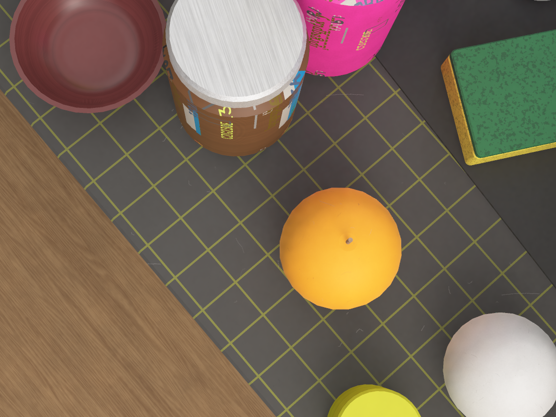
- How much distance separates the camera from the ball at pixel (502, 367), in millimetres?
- It's about 448 mm away.
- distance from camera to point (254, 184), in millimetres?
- It's roughly 523 mm from the lens.
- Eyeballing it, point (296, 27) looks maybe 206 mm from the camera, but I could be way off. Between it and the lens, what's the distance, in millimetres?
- Point (296, 27) sits about 416 mm away.
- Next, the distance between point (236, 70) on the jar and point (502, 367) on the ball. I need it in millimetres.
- I get 213 mm.
